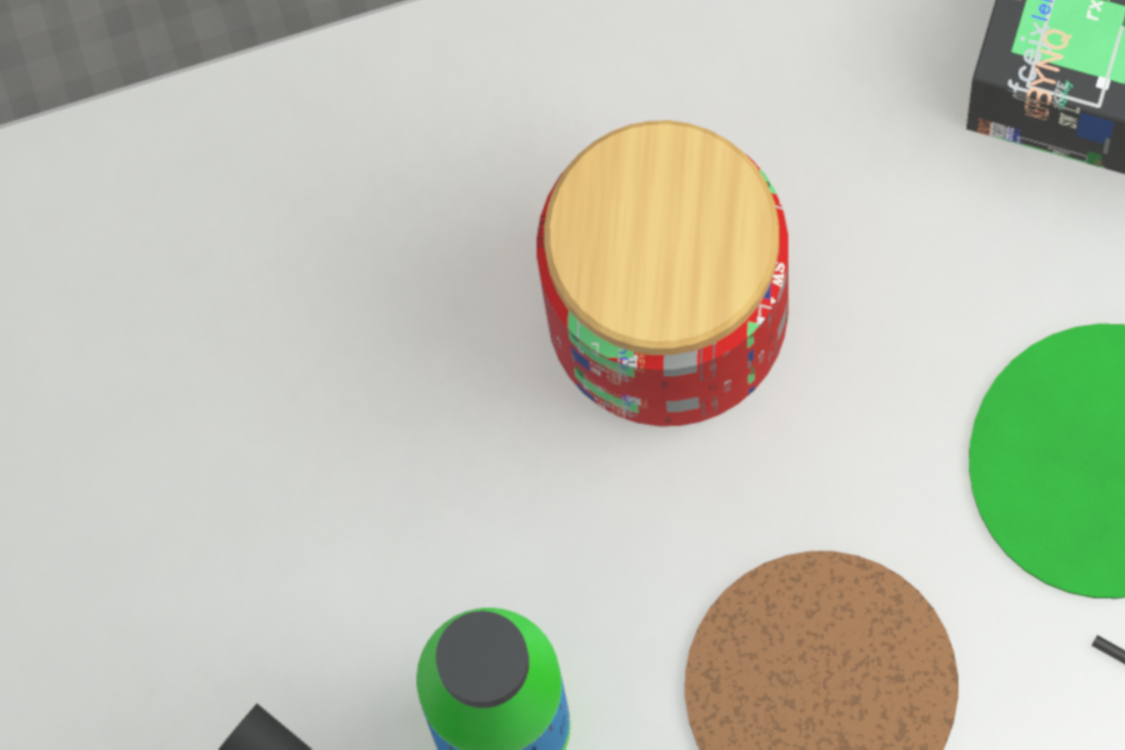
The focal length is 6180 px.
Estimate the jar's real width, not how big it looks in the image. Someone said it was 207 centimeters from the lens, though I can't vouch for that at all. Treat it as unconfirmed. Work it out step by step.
Depth ≈ 207.8 cm
Opposite edges: (539, 273), (788, 273)
Size in pixels = 788 − 539 = 249 px
Real size = depth × size in pixels ÷ focal length = 207.8 × 249 ÷ 6180 = 8.4 cm
